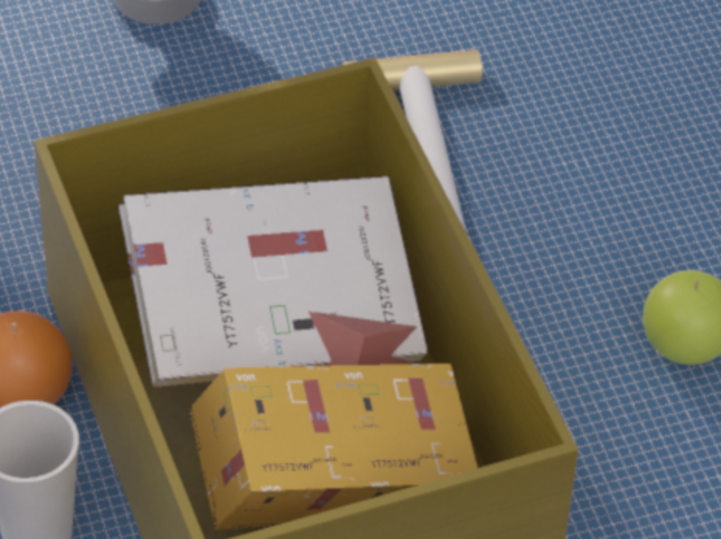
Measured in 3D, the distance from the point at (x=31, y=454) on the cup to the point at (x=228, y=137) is 0.28 m.
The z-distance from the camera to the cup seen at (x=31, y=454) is 1.92 m.
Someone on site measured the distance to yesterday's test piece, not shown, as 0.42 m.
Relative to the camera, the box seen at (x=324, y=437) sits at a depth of 1.83 m.
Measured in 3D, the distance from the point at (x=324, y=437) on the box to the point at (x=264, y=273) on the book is 0.15 m.
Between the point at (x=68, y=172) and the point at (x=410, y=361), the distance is 0.28 m.
